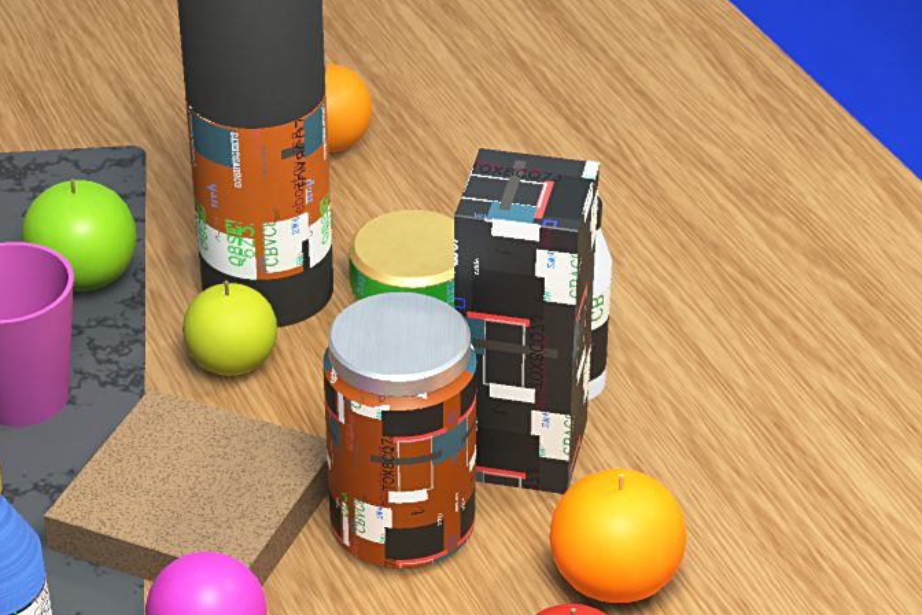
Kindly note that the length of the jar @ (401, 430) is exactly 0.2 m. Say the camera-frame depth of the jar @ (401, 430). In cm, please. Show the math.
Real size ≈ 20.0 cm (your figure)
Edge pixels: (399, 293), (399, 567)
Size in pixels = 567 − 293 = 274 px
Focal length ≈ 2360 px
Distance = focal length × real size / size in pixels = 2360 × 20.0 / 274 = 172.3 cm
